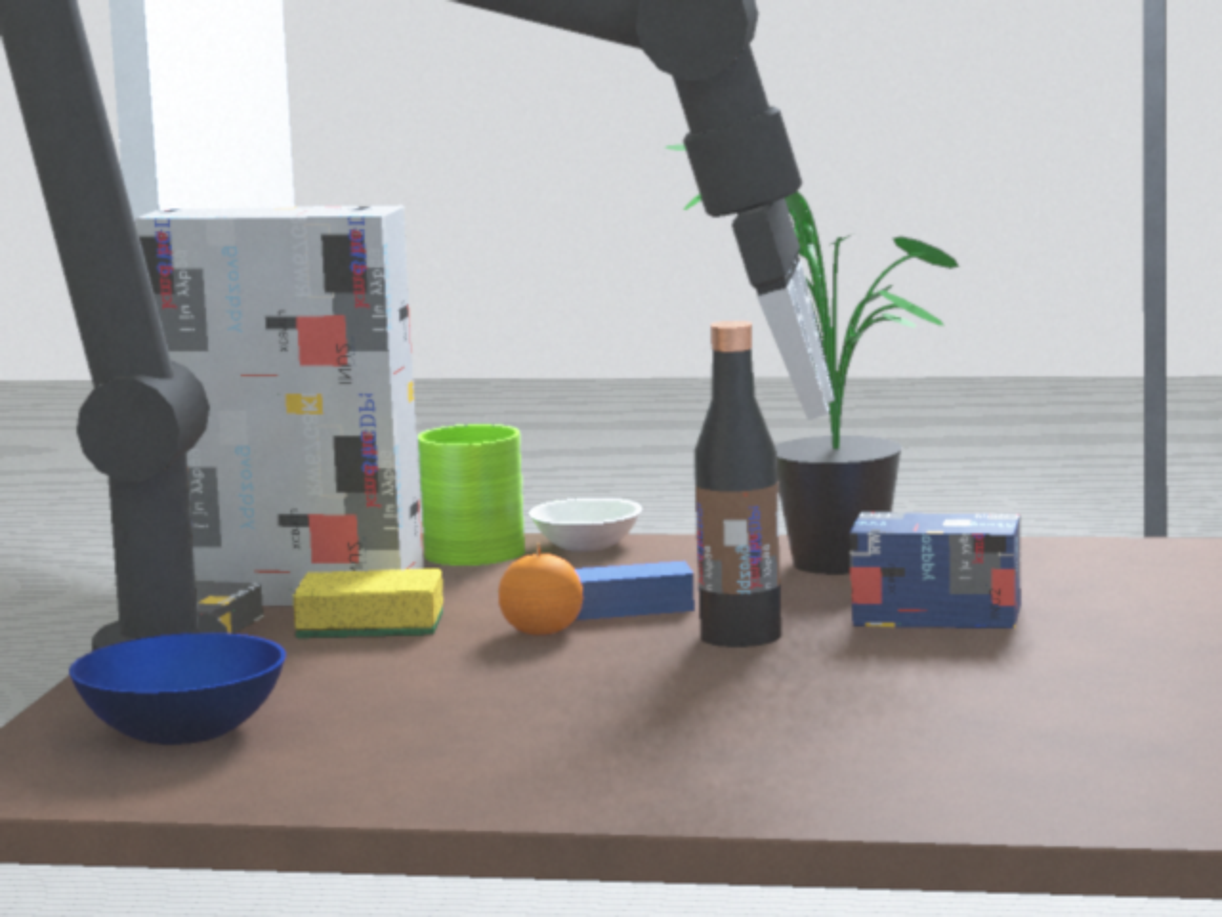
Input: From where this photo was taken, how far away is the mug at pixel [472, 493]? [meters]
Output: 2.44 metres
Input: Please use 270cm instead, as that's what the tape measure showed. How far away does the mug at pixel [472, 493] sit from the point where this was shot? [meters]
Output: 2.7 metres
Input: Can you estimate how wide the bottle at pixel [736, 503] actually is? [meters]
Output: 0.06 metres
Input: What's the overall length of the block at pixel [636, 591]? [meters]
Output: 0.09 metres
